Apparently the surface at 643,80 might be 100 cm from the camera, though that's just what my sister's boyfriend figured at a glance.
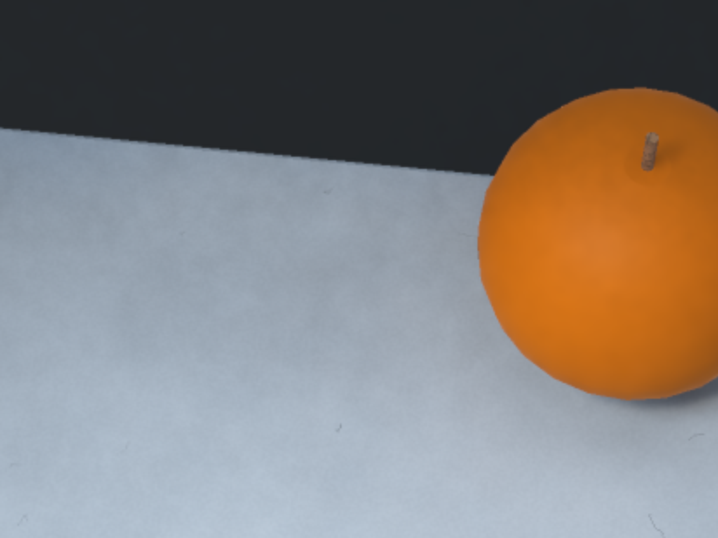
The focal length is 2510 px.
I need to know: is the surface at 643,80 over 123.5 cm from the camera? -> yes
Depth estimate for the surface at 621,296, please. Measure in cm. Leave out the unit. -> 49.1
